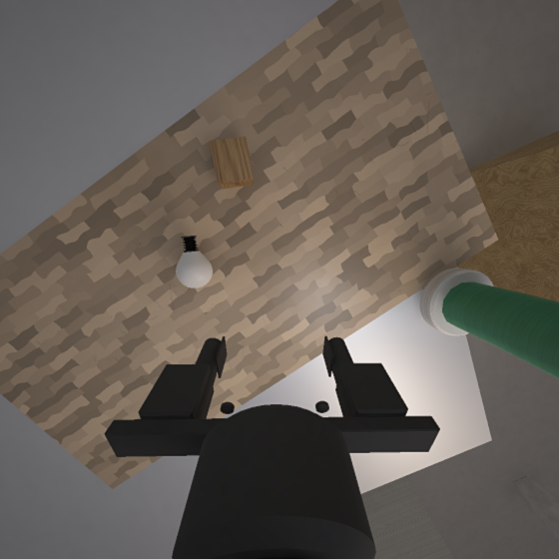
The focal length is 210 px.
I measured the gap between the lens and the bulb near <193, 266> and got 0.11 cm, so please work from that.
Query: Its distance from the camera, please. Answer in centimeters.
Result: That 0.11 cm doesn't fit this picture. I'd estimate 22.7 cm.
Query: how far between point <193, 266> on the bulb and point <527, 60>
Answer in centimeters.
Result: approximately 187.5 cm
